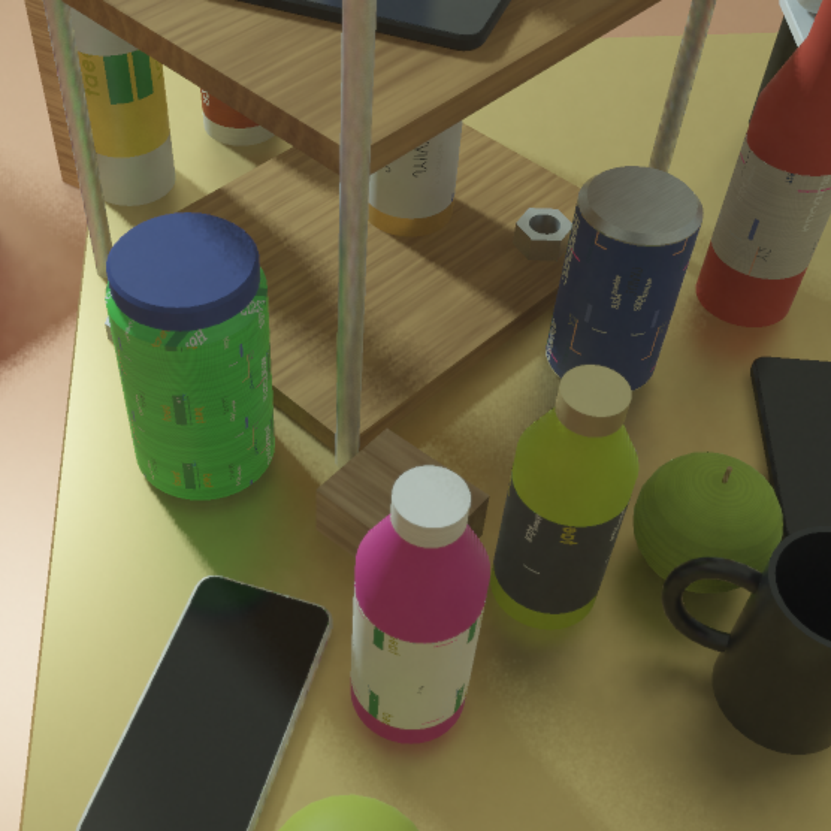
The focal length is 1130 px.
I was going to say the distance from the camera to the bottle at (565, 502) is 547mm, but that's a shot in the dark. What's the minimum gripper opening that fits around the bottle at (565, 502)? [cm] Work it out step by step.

Distance from the camera ≈ 51.0 cm
Opposite edges: (510, 478), (624, 516)
Span in pixels = √((624 - 510)² + (516 - 478)²) = 120 px
Actual span = distance from the camera × span in pixels / focal length = 51.0 × 120 / 1130 = 5.4 cm
